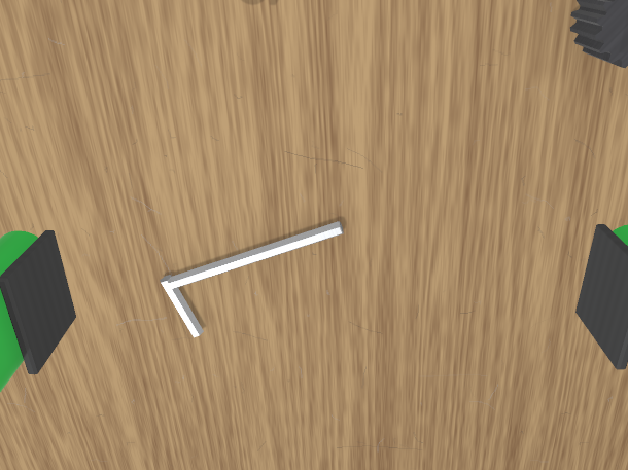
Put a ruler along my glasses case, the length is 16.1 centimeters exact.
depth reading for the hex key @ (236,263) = 22.1 centimeters
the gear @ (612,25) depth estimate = 16 centimeters
